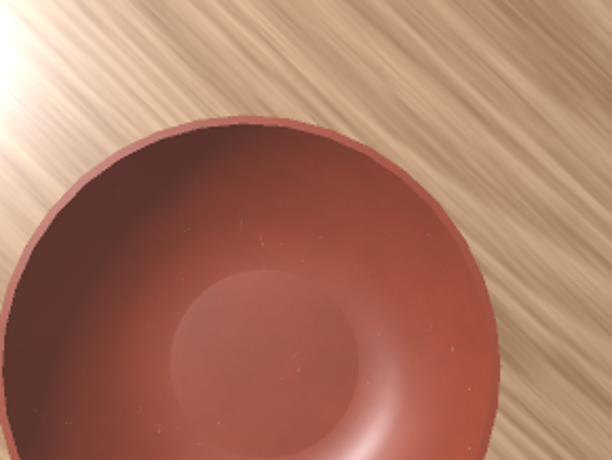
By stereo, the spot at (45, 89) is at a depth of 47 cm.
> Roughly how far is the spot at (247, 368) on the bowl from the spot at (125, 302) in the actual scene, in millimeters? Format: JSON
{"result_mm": 73}
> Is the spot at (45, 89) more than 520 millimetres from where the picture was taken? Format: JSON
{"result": false}
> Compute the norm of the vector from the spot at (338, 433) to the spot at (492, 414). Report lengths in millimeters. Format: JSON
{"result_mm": 95}
